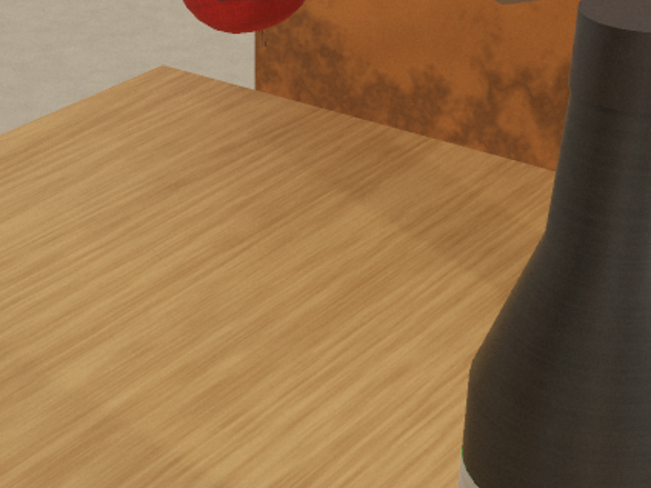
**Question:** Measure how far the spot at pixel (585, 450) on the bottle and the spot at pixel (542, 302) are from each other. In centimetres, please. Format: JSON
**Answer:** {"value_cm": 3.5}

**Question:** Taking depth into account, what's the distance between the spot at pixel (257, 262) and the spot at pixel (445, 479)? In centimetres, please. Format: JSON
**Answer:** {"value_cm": 19.4}

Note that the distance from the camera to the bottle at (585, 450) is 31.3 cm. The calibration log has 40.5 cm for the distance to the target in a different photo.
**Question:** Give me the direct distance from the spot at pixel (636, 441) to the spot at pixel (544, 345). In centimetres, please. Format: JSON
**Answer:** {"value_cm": 3}

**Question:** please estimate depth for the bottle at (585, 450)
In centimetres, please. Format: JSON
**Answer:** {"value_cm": 31.3}

